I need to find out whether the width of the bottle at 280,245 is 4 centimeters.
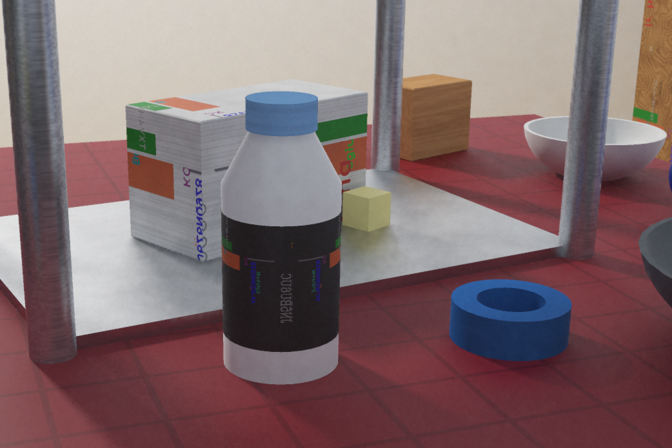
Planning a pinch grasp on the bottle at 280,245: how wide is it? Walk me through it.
Distance from the camera ≈ 45.4 cm
Endpoints: (221, 237), (340, 237)
Size in pixels = 340 - 221 = 119 px
Focal length ≈ 1080 px
Physical size = distance from the camera × size in pixels / focal length = 45.4 × 119 / 1080 = 5.0 cm
